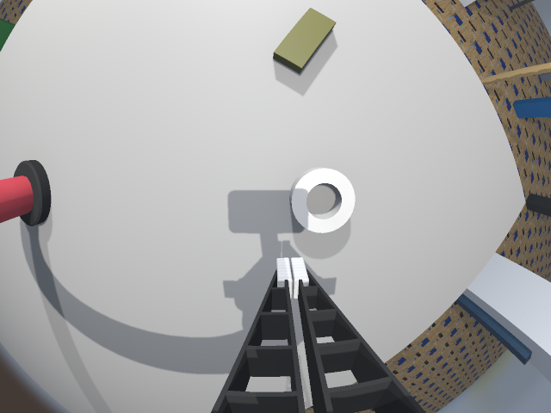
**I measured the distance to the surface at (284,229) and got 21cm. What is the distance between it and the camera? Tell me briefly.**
21cm from the camera.

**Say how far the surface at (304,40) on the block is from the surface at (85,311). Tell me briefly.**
41.7cm

